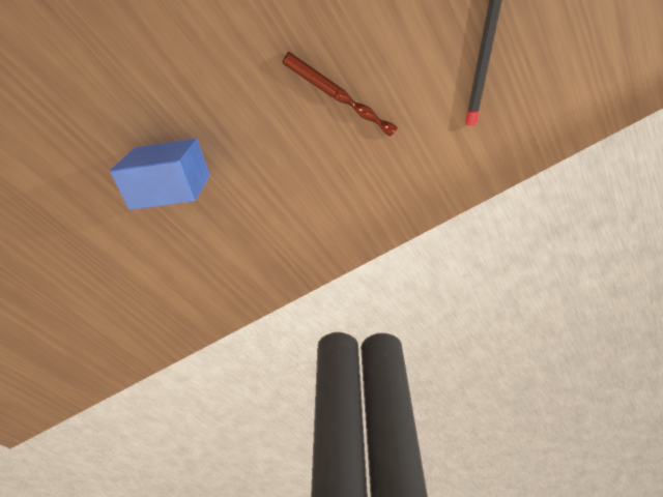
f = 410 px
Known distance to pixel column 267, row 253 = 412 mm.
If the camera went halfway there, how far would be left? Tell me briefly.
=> That would be 206 mm.
